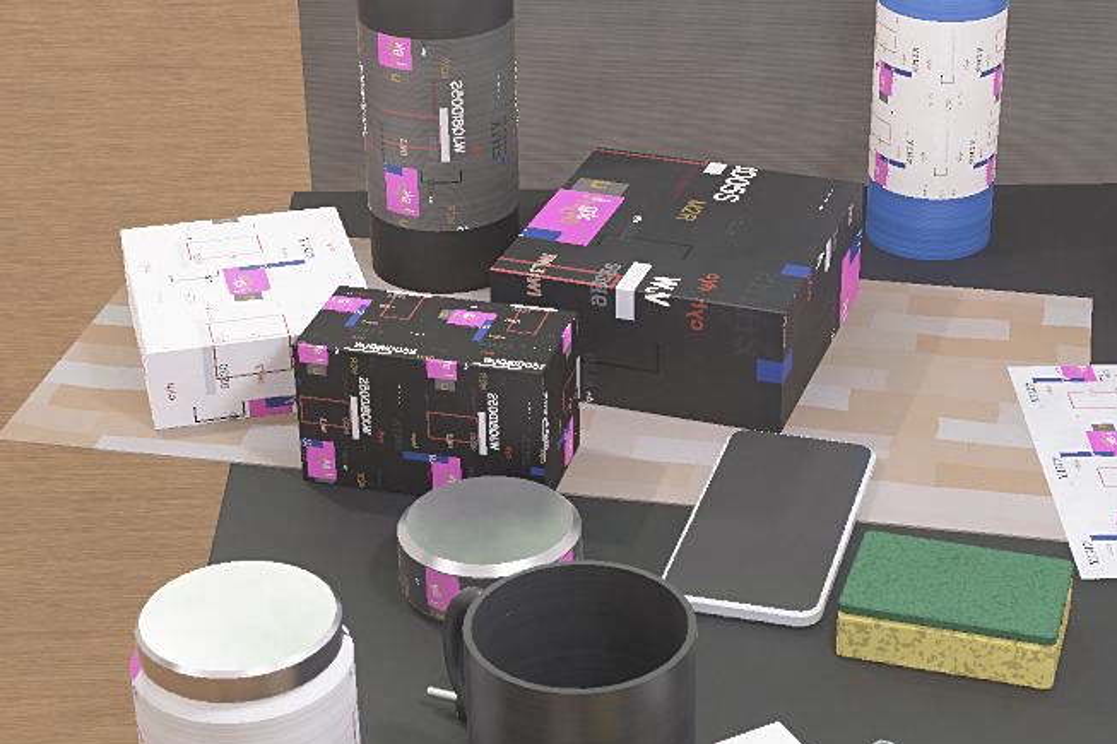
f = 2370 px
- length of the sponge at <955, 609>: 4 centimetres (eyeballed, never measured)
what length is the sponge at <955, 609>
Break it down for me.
Distance ≈ 104.6 cm
Endpoints: (842, 590), (1065, 626)
Apparent size = √((1065 - 842)² + (626 - 590)²) = 226 px
Actual size = distance · apparent size / focal length = 104.6 · 226 / 2370 = 10.0 cm
